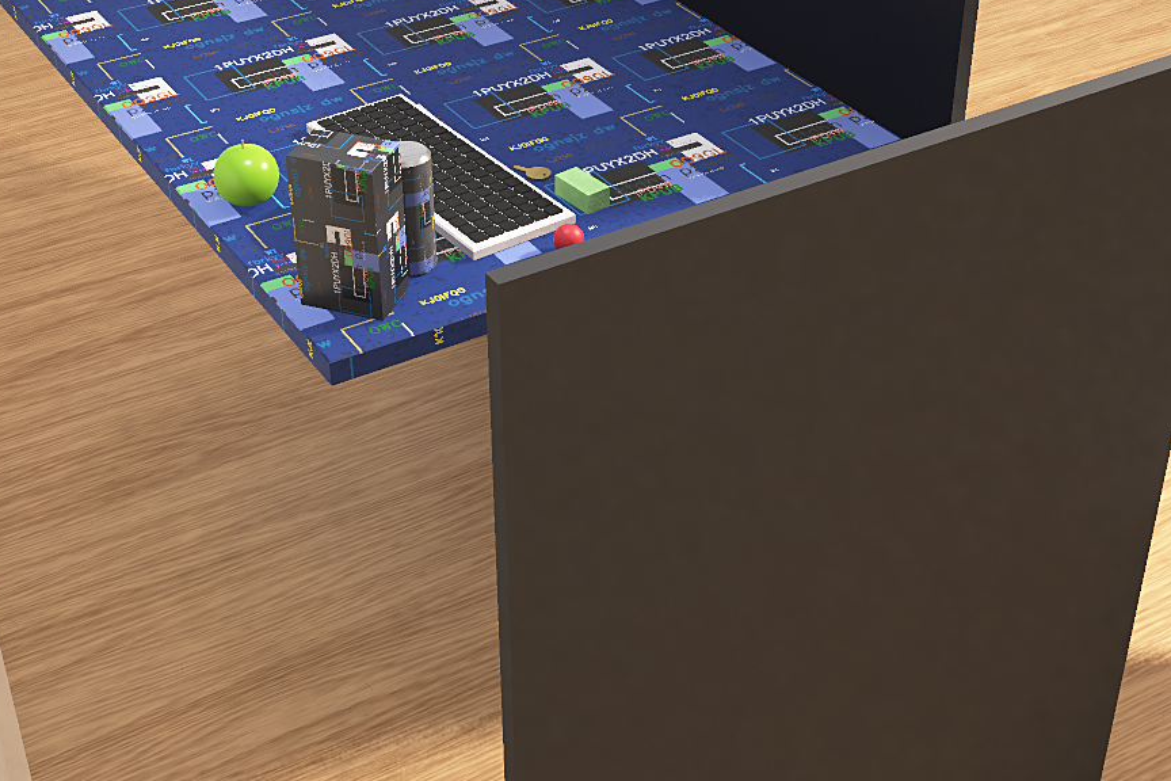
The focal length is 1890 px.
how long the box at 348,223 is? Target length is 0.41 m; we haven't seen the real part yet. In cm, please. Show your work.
Distance ≈ 185.2 cm
Edges: (341, 133), (353, 314)
Apparent span = √((353 − 341)² + (314 − 133)²) = 181 px
Actual span = distance × apparent span ÷ focal length = 185.2 × 181 ÷ 1890 = 17.7 cm
